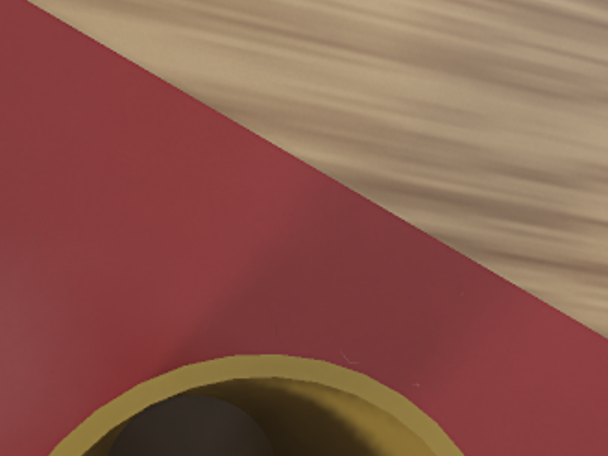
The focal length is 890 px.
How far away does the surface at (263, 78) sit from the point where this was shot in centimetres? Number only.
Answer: 23.8
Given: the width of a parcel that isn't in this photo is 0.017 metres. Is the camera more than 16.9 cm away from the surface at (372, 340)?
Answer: Yes
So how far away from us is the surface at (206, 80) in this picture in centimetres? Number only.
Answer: 23.5
